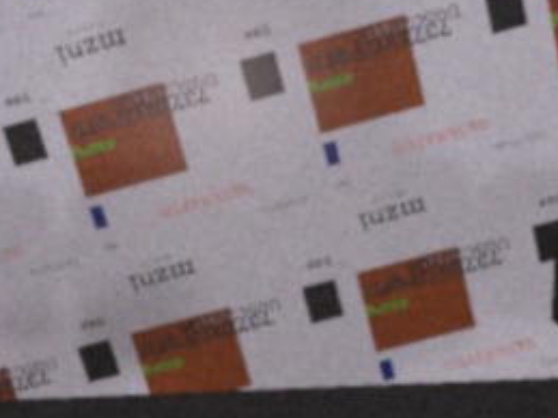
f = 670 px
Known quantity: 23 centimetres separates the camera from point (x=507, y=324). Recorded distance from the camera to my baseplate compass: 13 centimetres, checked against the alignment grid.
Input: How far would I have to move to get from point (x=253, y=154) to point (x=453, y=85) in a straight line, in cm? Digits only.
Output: 6.4
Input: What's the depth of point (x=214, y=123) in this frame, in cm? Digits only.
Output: 20.2
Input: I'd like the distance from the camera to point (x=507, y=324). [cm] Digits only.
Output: 23
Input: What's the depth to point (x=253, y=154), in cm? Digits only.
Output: 20.6
